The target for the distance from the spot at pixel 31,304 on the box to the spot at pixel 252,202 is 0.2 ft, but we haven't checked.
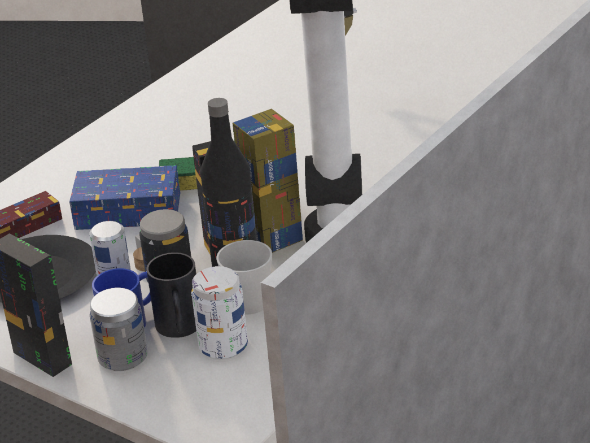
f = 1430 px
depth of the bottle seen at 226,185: 7.1 ft
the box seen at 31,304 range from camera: 6.7 ft
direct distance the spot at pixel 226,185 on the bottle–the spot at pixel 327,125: 0.6 ft
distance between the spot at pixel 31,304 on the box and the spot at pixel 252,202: 1.3 ft
